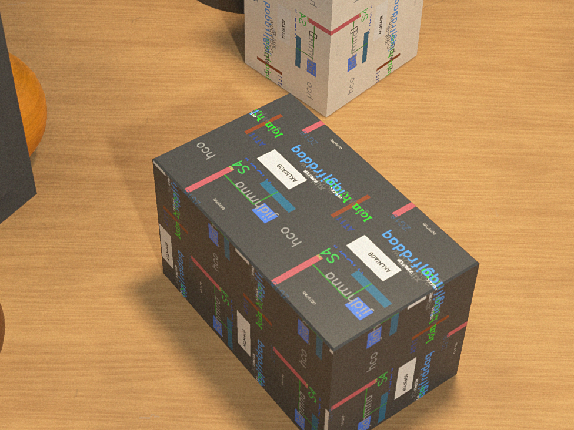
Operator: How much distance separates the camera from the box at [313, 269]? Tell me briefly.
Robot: 439 mm or so.
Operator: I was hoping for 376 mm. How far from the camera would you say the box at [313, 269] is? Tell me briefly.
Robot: Maybe 439 mm.
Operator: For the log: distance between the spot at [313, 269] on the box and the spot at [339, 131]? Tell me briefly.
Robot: I get 171 mm.
